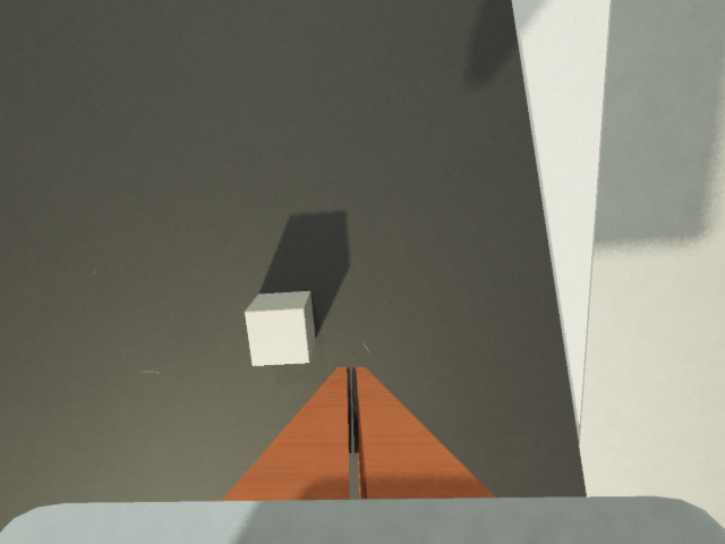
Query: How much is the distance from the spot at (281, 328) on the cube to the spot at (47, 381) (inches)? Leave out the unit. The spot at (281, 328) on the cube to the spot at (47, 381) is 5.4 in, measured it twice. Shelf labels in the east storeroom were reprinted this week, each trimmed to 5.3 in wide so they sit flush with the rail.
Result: 5.4
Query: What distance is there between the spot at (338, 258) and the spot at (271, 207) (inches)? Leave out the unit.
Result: 1.5
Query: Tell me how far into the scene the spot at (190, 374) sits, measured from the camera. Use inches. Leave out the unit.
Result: 8.1
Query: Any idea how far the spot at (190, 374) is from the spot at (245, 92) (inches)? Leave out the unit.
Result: 5.4
